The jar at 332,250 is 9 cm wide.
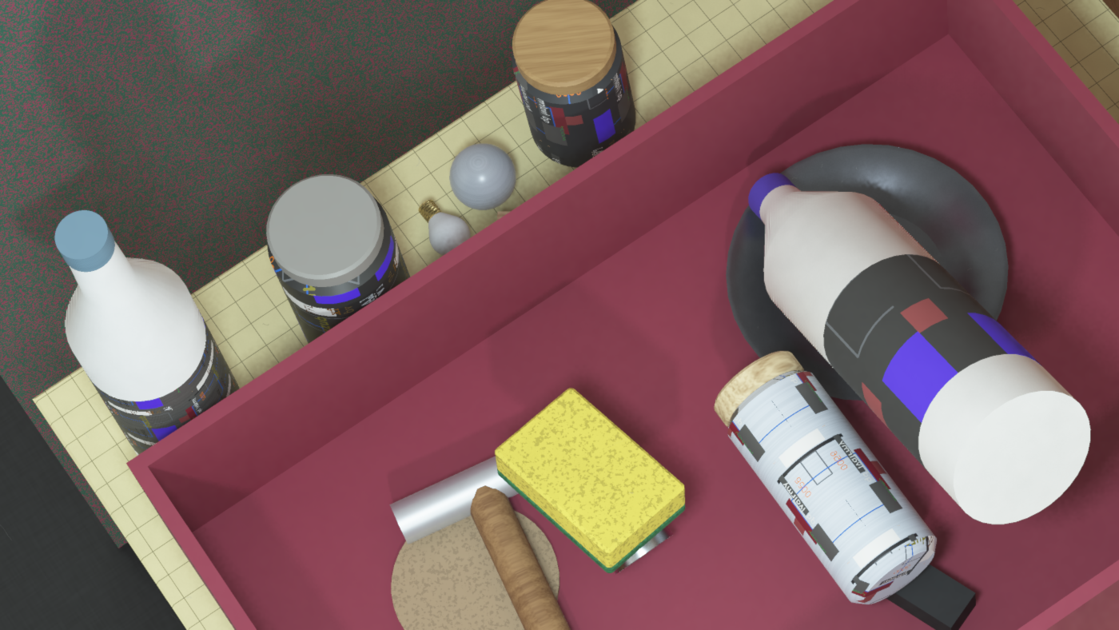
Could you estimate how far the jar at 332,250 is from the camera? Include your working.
Real span = 9.0 cm (from the question)
Edge pixels: (277, 274), (388, 222)
Span in pixels = sqrt((388 - 277)**2 + (274 - 222)**2) = 123 px
Focal length ~ 3540 px
Depth = focal length * real span / span in pixels = 3540 * 9.0 / 123 = 259.0 cm
